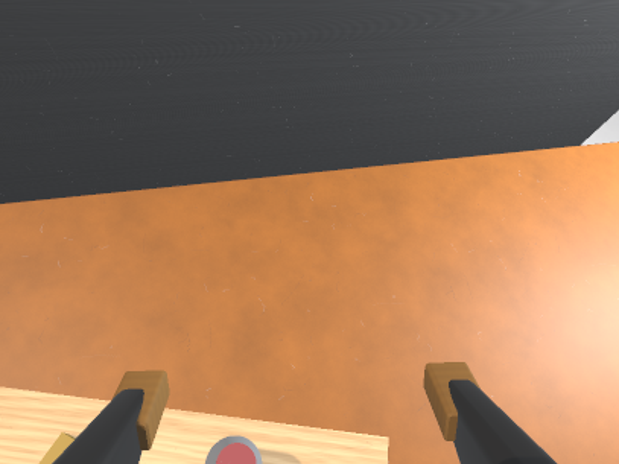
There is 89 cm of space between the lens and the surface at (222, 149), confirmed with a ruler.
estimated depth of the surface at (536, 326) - 61 cm.
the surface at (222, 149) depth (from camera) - 89 cm.
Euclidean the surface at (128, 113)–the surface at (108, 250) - 29 cm.
